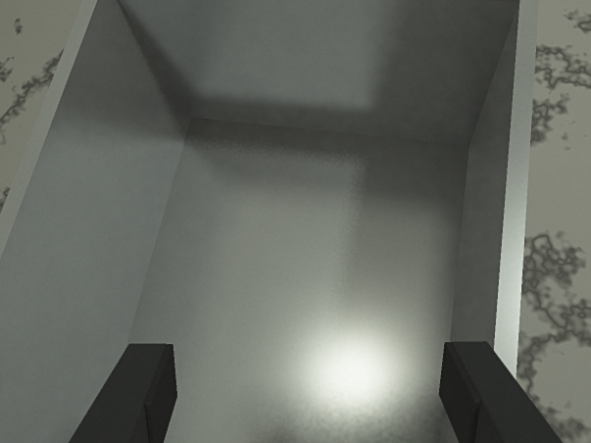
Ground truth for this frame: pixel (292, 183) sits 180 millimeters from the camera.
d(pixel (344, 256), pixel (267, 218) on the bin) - 29 millimeters
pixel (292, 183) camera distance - 180 millimeters
